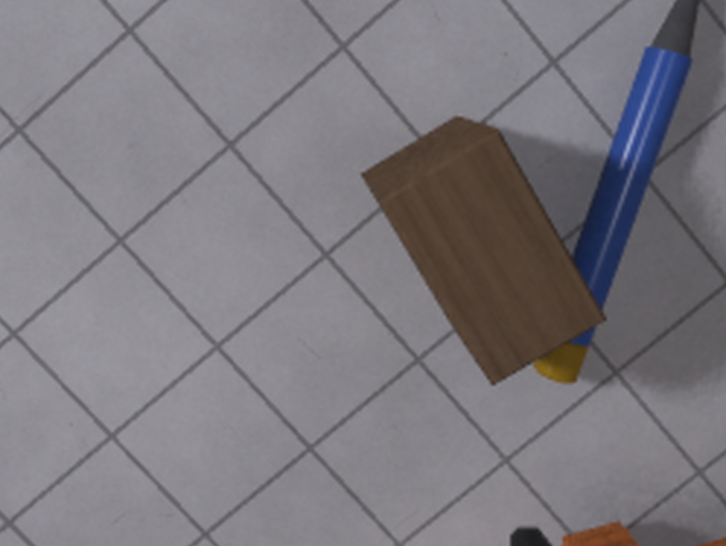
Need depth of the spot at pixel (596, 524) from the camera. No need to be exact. 29 centimetres
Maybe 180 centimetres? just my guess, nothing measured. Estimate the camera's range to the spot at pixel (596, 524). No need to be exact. 29 centimetres
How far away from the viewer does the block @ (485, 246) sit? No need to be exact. 21 centimetres
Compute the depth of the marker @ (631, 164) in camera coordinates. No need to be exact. 25 centimetres
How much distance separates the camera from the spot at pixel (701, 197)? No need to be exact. 27 centimetres
